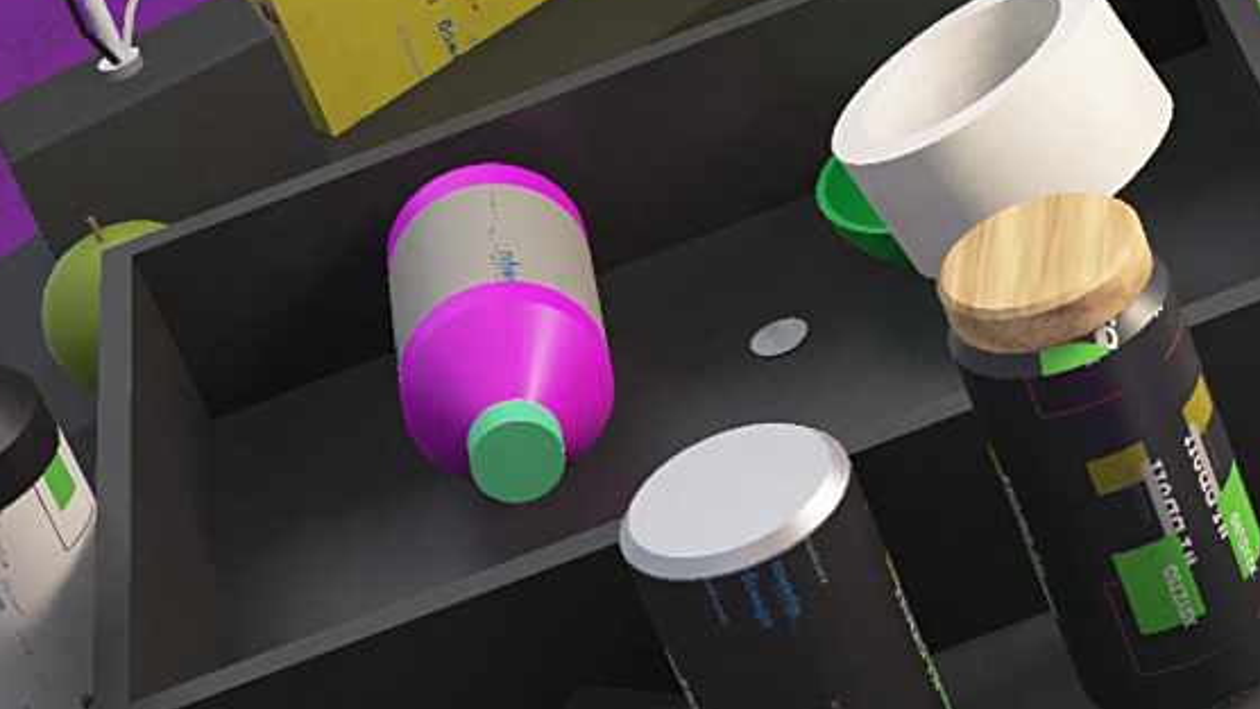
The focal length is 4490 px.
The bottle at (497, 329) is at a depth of 1.45 metres.
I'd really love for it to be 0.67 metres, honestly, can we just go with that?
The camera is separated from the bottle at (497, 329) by 1.45 metres.
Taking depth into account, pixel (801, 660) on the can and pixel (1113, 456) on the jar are 0.1 metres apart.
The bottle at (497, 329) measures 0.07 metres across.
